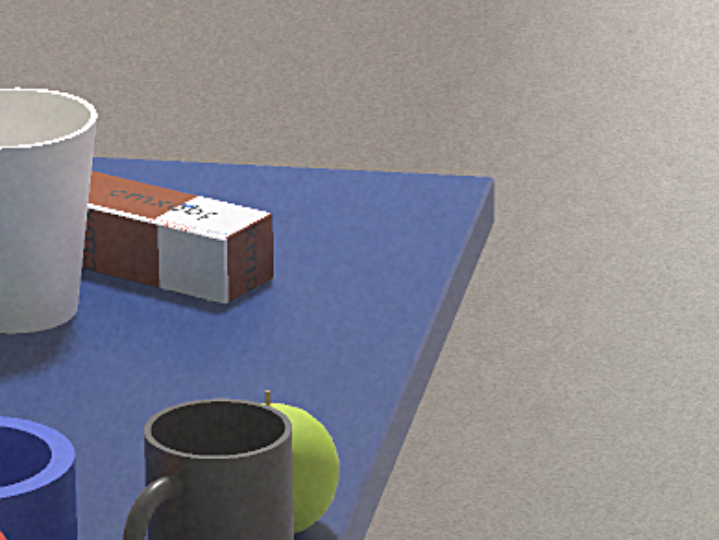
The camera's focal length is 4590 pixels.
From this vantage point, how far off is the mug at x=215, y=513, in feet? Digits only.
6.8
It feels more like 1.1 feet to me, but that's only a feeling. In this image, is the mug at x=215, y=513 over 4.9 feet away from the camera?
Yes
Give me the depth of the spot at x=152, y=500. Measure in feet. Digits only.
6.7
